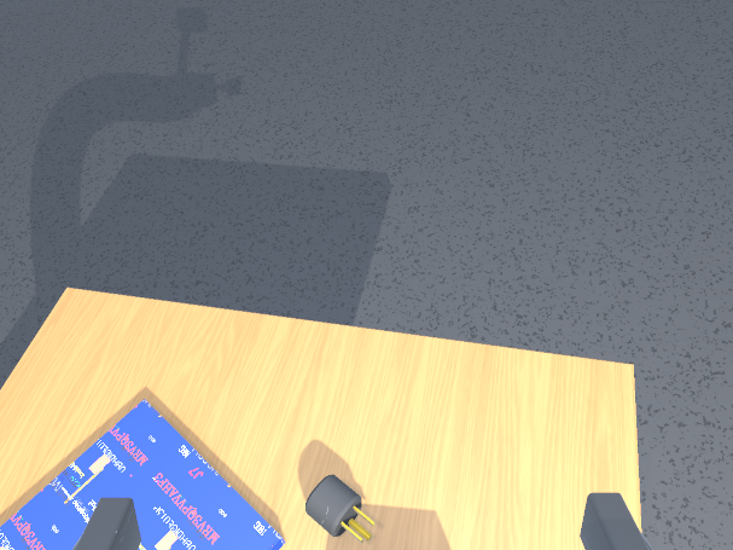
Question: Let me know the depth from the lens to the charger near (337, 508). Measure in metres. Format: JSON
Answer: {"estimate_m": 0.408}

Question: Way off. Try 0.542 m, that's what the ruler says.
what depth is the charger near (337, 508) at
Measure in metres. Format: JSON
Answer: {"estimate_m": 0.542}

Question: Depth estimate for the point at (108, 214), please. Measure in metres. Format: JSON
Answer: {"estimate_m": 2.243}

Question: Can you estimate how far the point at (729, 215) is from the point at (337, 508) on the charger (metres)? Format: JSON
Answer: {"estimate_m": 1.856}

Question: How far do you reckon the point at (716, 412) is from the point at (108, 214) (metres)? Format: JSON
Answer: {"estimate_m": 2.035}

